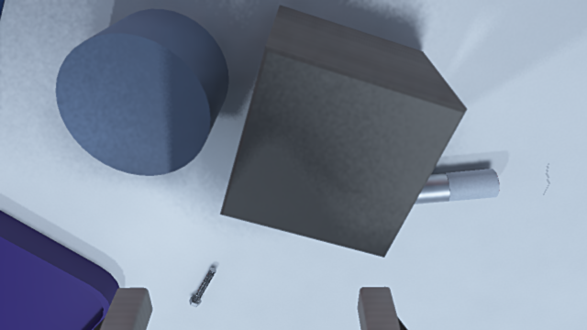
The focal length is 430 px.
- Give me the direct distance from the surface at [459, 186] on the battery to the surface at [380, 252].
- 5.1 cm
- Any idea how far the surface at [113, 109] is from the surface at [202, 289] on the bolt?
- 10.3 cm
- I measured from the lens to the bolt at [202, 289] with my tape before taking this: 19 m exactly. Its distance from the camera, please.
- That 19 m doesn't fit this picture. I'd estimate 19.3 cm.
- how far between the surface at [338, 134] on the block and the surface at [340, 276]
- 10.6 cm
